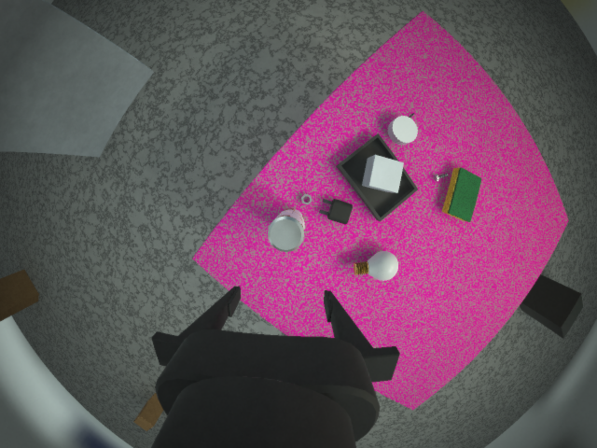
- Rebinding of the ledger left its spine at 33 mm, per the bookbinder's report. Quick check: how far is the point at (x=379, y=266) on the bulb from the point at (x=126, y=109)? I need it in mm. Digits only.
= 1716
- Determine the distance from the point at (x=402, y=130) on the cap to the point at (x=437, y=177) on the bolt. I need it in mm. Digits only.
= 126
